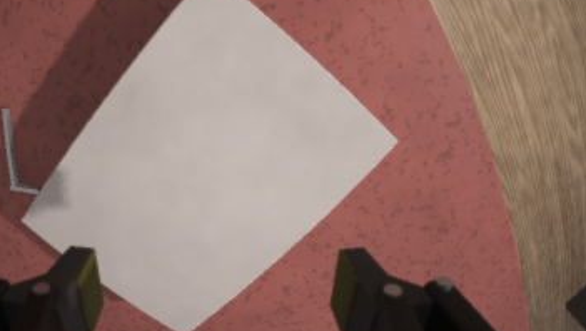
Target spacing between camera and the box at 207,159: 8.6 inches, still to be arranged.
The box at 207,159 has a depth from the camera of 7.5 inches.
